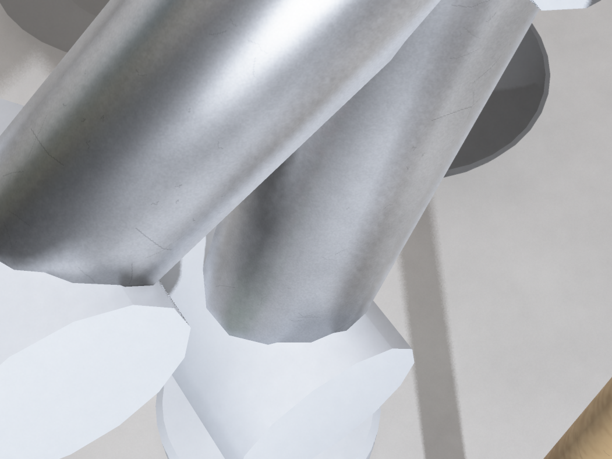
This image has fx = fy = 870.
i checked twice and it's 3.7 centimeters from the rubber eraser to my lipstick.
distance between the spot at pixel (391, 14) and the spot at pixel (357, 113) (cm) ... 4.1
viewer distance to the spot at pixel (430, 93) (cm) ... 24.6
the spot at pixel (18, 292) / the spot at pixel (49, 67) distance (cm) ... 39.9
